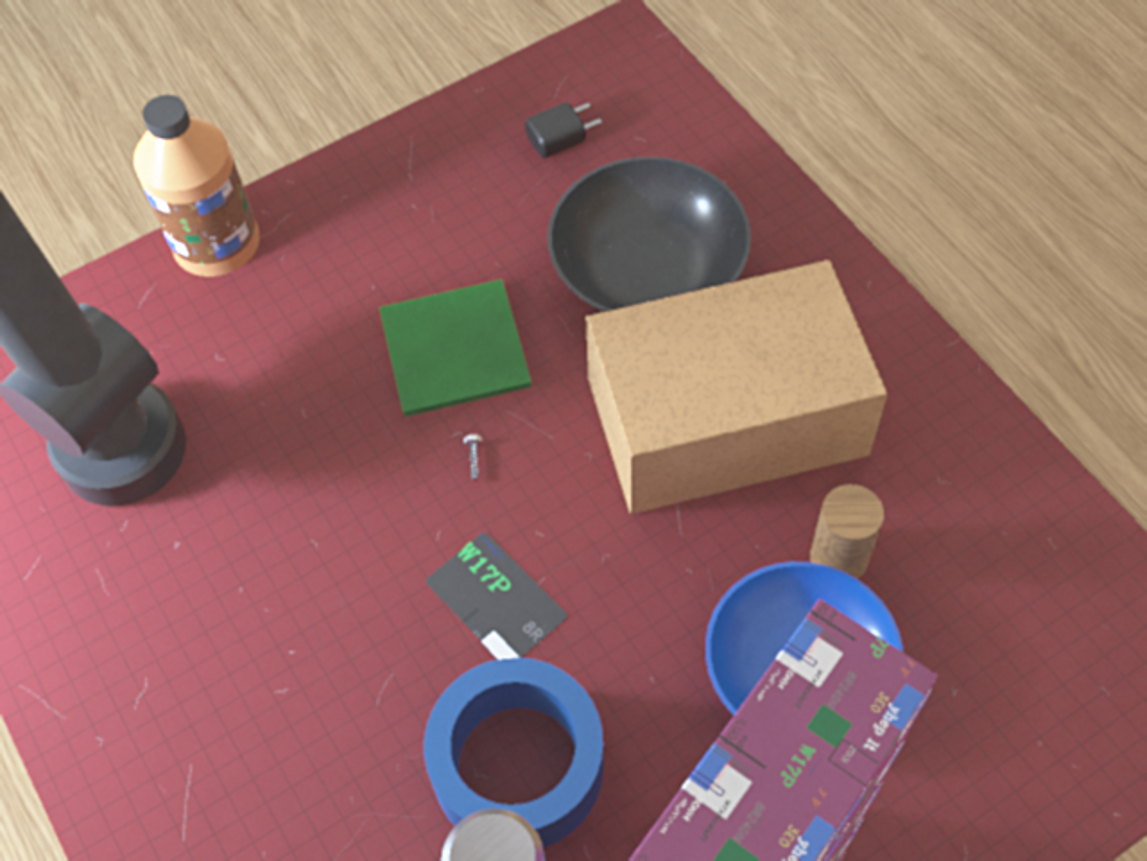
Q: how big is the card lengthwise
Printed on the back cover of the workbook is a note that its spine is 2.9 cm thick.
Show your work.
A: Distance ≈ 96.9 cm
Edge pixels: (453, 557), (537, 640)
Span in pixels = √((537 - 453)² + (640 - 557)²) = 118 px
Focal length ≈ 1450 px
Physical span = distance · span in pixels / focal length = 96.9 · 118 / 1450 = 7.9 cm
